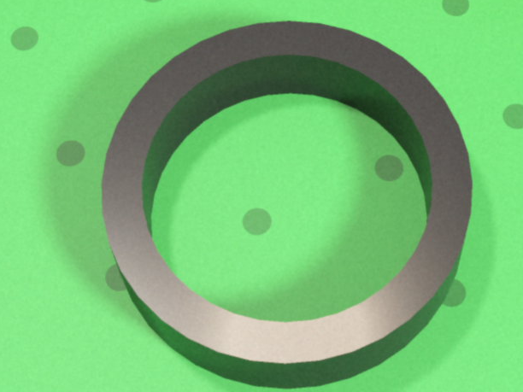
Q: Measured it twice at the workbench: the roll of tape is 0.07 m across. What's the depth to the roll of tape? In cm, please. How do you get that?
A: True span ~ 7.0 cm (your figure)
Endpoints: (105, 161), (462, 245)
Span in the image = sqrt((462 - 105)**2 + (245 - 161)**2) = 367 px
Focal length ~ 1510 px
Distance from the camera = focal length * true span / span in the image = 1510 * 7.0 / 367 = 28.8 cm
